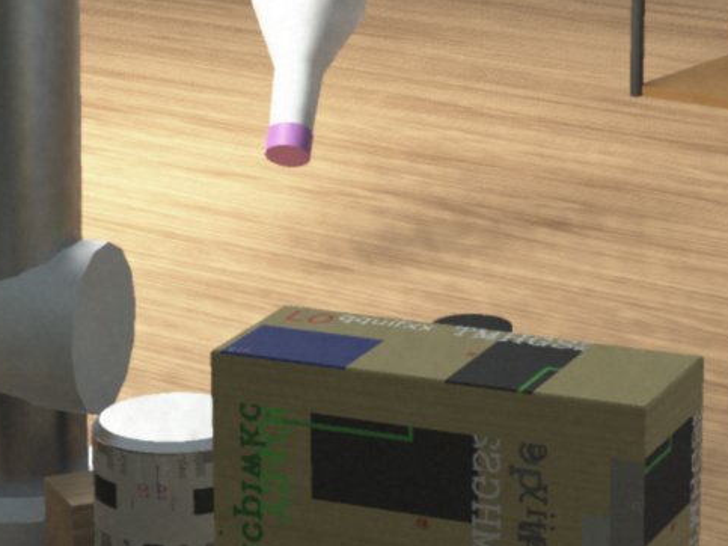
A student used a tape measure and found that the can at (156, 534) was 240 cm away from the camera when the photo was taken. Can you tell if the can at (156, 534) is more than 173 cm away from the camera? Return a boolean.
True
